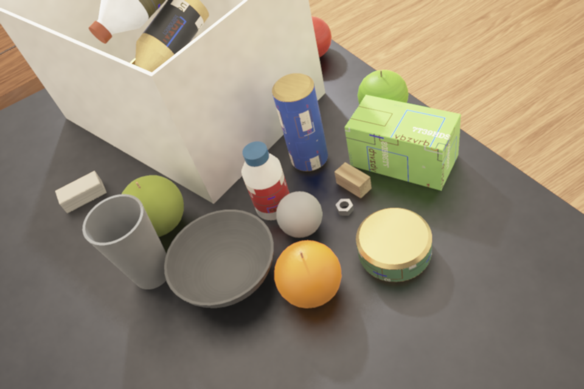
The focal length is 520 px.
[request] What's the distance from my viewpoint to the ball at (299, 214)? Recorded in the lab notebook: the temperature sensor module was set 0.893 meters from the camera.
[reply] approx. 0.615 meters
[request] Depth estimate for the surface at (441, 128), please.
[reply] approx. 0.628 meters
